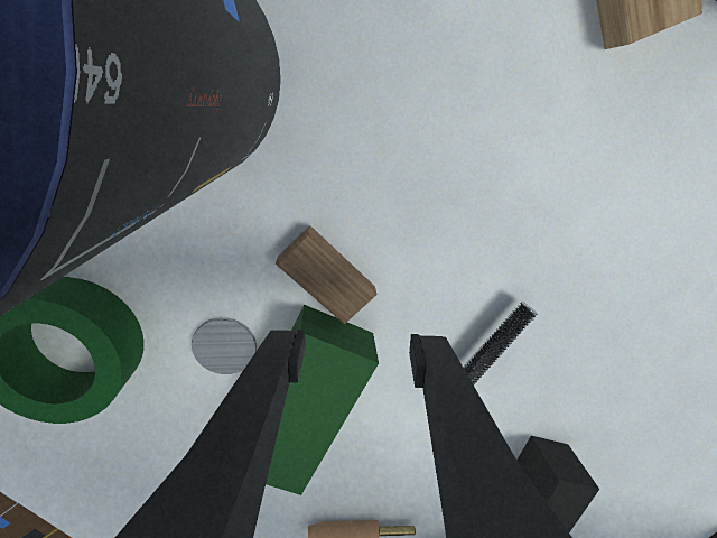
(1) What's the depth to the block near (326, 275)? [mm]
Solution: 148 millimetres
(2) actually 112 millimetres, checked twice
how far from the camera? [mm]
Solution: 112 millimetres
